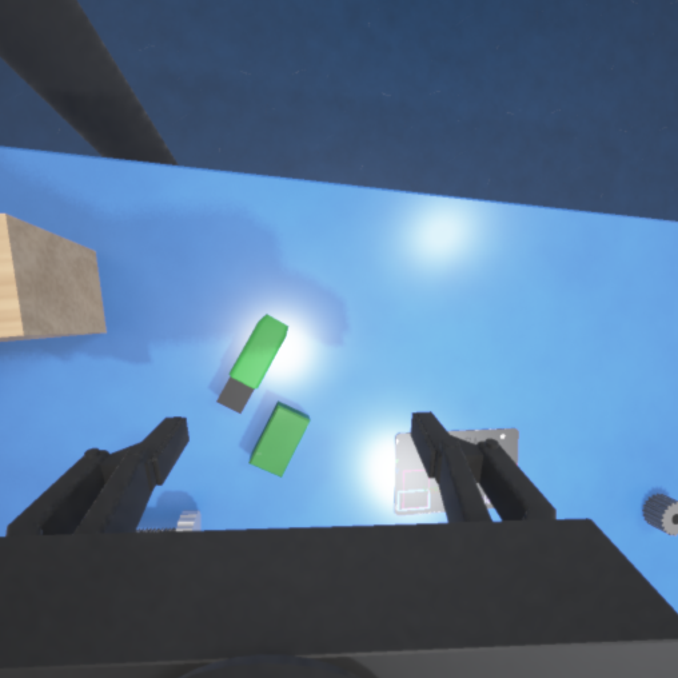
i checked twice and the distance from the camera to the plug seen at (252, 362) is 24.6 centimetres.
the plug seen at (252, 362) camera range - 24.6 centimetres
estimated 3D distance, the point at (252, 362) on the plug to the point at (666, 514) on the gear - 36.2 centimetres
